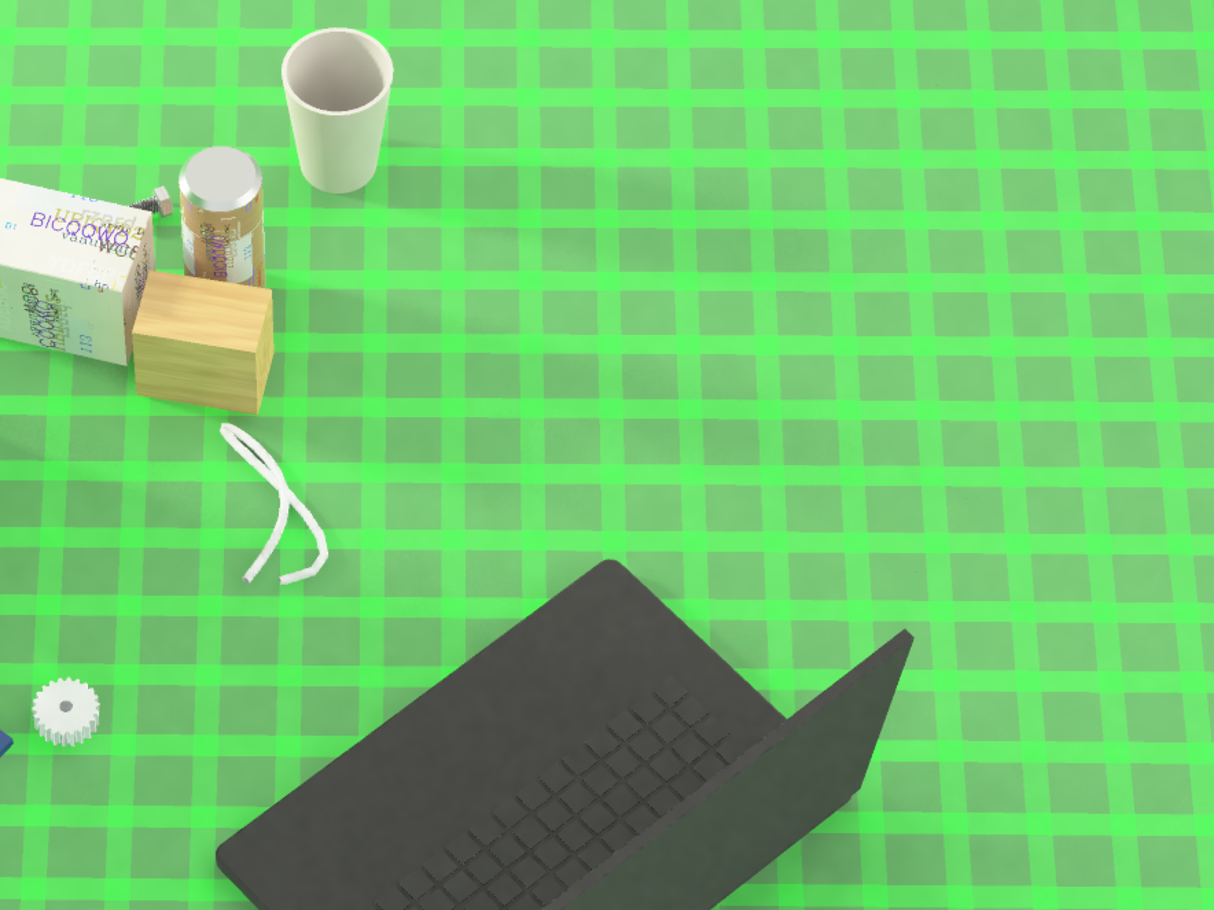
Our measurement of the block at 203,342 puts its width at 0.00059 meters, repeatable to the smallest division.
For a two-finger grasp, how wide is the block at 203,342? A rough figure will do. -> About 0.1 meters, going by the photo. Is 0.00059 meters a typo?
